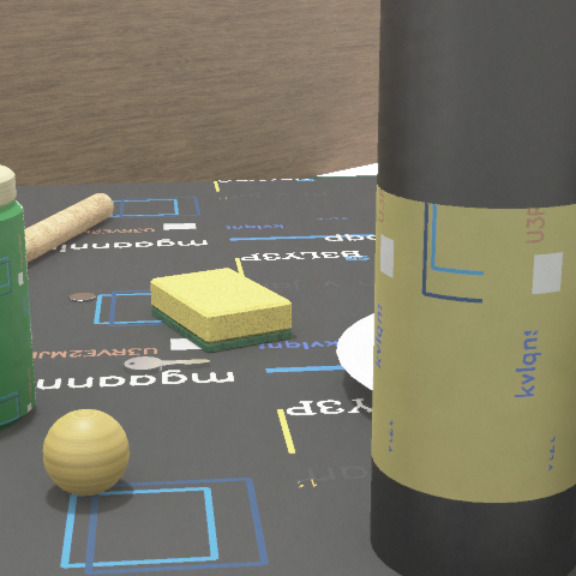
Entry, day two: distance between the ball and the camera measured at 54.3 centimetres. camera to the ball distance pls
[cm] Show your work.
Depth ≈ 54.3 cm (from the question)
There's nothing to calculate: the depth is 54.3 cm.
